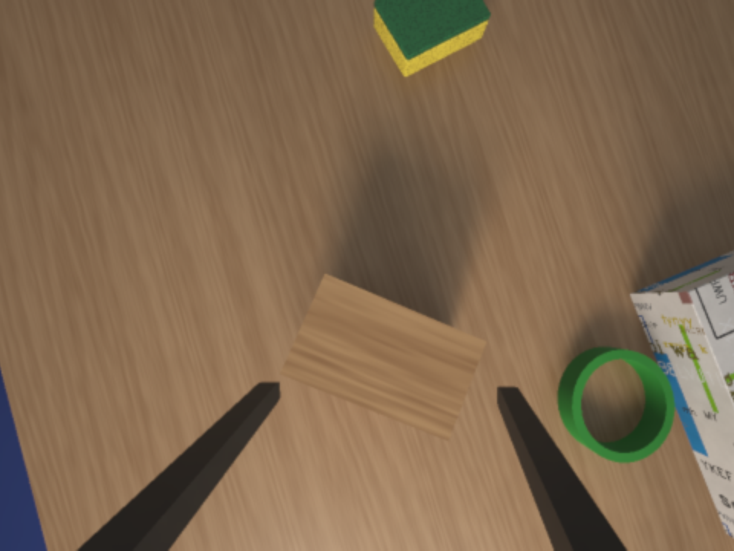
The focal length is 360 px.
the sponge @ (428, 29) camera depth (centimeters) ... 29.9
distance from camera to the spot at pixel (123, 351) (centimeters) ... 31.1
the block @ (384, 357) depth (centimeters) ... 21.4
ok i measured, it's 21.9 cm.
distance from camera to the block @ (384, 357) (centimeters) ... 21.9
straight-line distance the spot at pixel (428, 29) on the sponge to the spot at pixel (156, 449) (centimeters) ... 40.9
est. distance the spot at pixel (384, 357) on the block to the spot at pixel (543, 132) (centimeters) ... 26.6
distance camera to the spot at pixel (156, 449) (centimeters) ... 31.2
